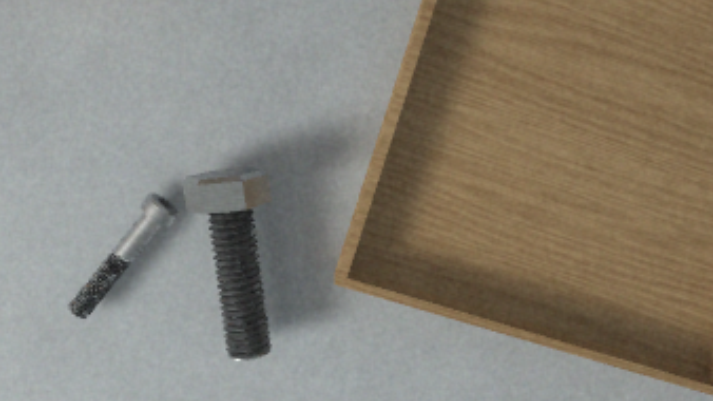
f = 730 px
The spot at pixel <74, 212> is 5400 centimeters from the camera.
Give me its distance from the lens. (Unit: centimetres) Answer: I think there's been a mix-up: it looks like 32.7 centimeters, not 5400 centimeters.
